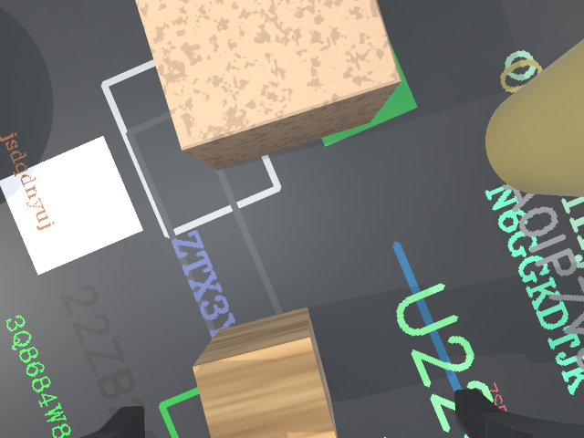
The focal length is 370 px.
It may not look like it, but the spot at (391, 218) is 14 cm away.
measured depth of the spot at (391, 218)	14 cm
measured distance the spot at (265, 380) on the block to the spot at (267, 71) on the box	8.5 cm
